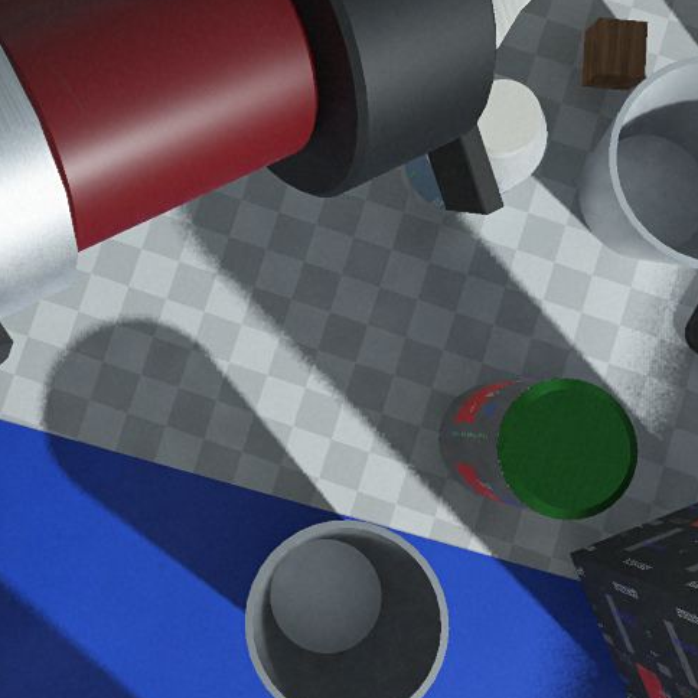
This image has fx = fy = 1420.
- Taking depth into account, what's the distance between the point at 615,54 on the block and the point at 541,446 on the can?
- ~21.9cm.
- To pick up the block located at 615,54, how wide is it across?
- ~2.7cm.
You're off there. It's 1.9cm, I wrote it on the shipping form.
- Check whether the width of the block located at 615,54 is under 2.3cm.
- Yes.
